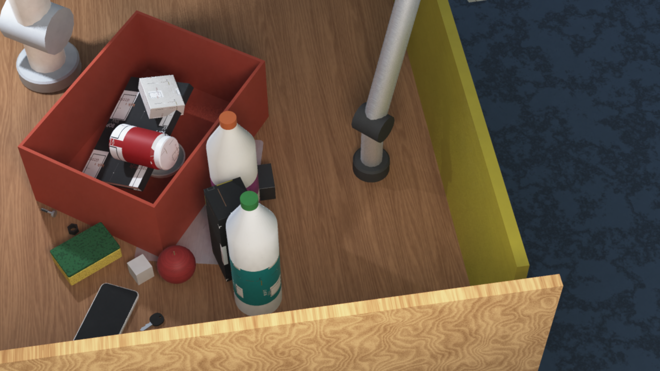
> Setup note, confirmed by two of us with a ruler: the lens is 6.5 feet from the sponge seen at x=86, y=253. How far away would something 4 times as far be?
26 feet.
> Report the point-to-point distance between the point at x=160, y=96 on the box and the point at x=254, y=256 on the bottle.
1.4 feet.
